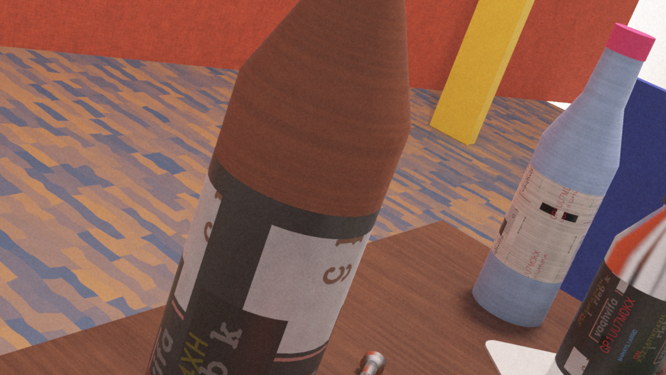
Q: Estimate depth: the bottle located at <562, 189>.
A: Maybe 64.3 centimetres.
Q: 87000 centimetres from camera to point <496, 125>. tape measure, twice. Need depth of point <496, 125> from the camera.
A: About 428.8 centimetres, going by the photo. Is 87000 centimetres a typo?
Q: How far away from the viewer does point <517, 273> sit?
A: Somewhere near 67 centimetres.
